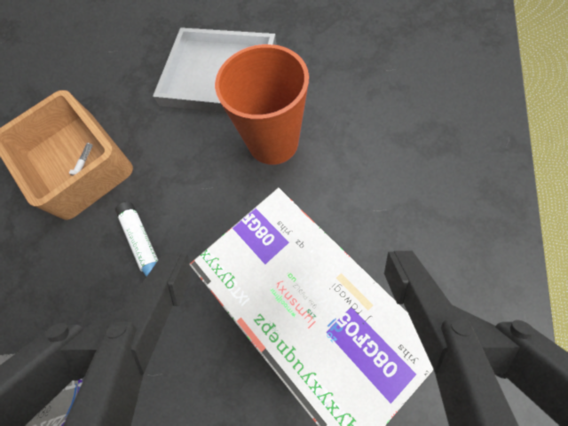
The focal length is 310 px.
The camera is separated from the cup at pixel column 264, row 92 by 0.274 m.
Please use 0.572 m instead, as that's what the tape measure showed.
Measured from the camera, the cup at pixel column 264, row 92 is 0.572 m away.
